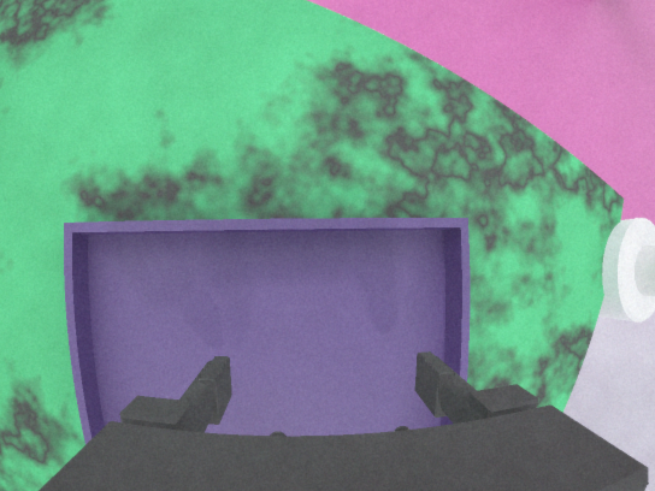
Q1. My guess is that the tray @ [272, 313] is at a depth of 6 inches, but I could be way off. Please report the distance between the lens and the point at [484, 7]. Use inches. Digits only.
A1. 48.3

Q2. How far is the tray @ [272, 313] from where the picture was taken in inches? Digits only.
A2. 7.9

